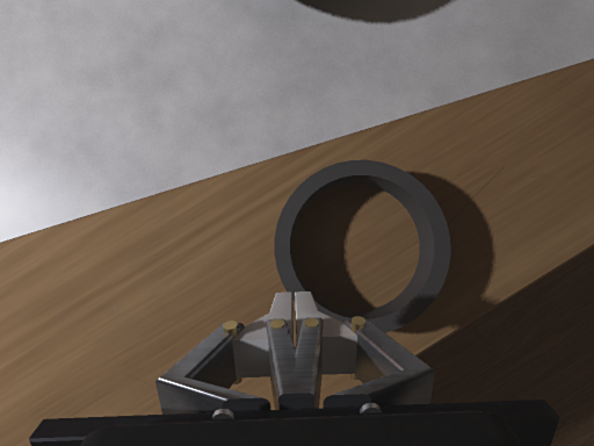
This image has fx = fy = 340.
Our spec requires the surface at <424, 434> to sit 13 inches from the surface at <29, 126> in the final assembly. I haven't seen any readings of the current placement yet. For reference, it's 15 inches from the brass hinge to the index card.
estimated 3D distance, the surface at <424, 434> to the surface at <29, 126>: 10.5 inches.
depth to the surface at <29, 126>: 8.5 inches.
